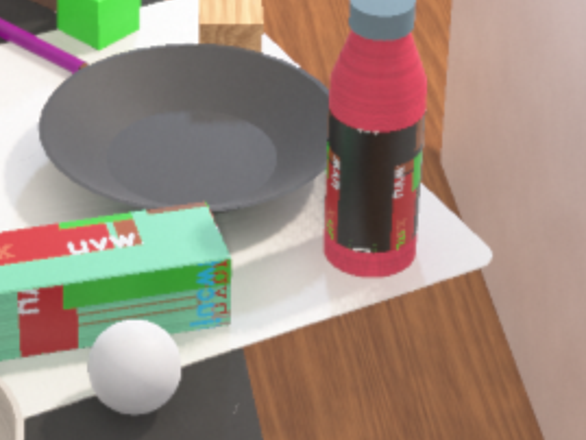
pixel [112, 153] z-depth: 1216 mm.
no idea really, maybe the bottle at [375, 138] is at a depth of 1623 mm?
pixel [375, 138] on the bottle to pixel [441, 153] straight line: 1253 mm.
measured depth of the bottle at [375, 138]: 1095 mm.
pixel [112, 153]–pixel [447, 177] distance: 1115 mm.
